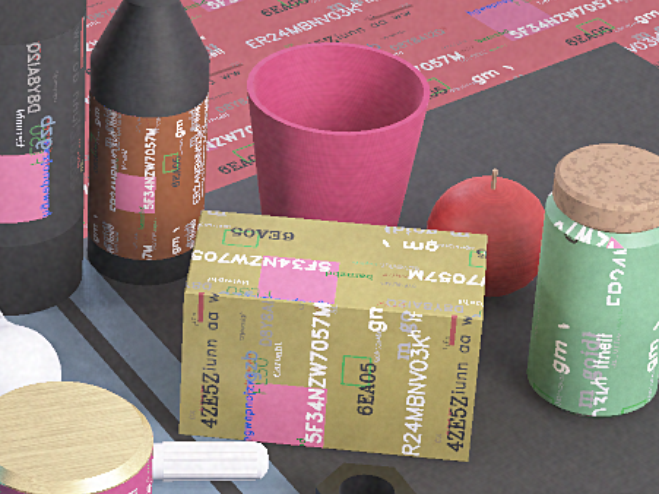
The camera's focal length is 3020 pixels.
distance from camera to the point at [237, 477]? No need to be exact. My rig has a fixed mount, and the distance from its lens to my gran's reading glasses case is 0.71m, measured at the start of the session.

Around 1.3m.

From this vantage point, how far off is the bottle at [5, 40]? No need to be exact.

Around 1.4m.

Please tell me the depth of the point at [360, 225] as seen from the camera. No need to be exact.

Around 1.4m.

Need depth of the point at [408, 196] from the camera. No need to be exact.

Around 1.6m.

